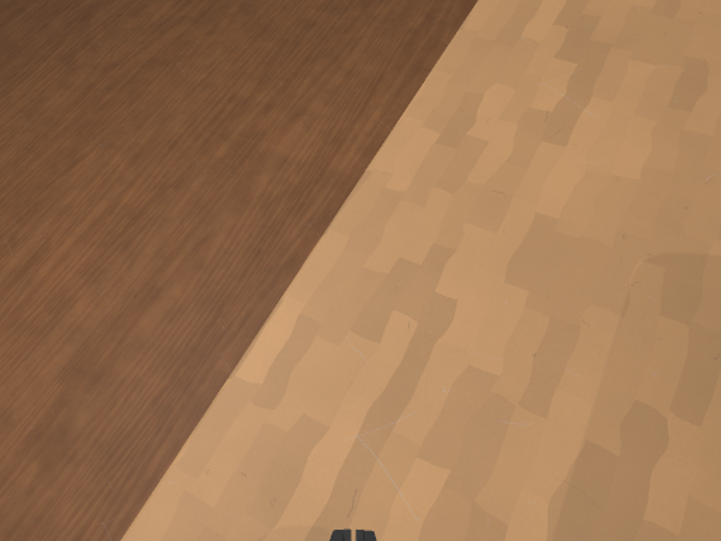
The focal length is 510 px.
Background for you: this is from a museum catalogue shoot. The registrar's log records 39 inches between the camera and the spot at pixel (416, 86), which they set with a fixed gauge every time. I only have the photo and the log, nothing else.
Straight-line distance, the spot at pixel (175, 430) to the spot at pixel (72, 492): 6 inches.
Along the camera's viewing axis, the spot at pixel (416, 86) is 39 inches out.
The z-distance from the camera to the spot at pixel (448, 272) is 5.3 inches.
